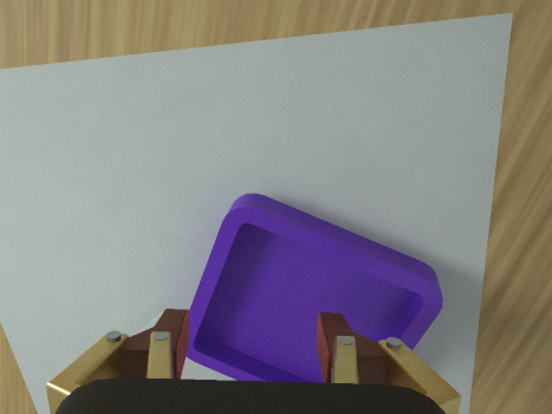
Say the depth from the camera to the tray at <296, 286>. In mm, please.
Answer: 213 mm.
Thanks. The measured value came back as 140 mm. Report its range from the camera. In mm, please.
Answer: 140 mm.
